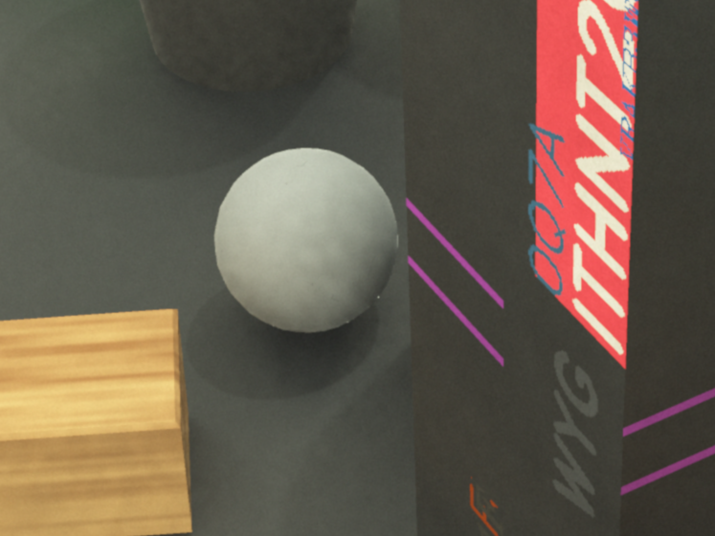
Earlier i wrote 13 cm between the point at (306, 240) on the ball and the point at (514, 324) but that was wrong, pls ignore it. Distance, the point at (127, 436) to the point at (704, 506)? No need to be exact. 15 cm
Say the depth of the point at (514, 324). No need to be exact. 49 cm
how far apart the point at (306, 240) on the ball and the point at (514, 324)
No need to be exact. 15 cm
